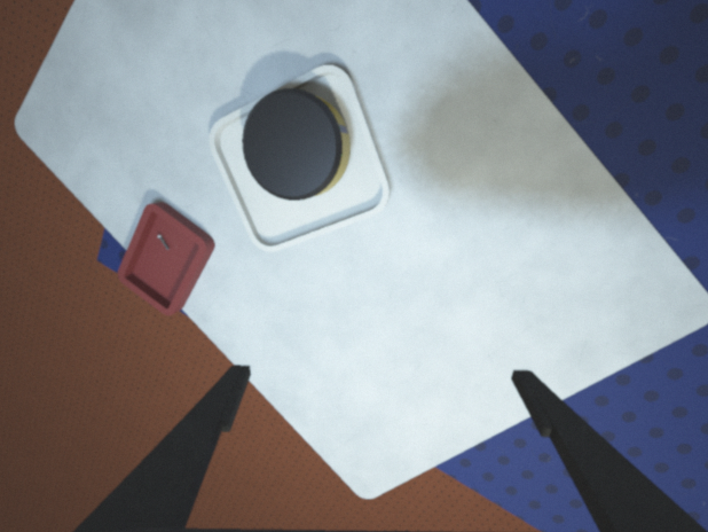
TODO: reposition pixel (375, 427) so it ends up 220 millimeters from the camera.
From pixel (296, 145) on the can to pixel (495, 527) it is 1512 millimeters.
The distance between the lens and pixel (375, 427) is 380 millimeters.
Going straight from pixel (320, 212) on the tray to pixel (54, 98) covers 297 millimeters.
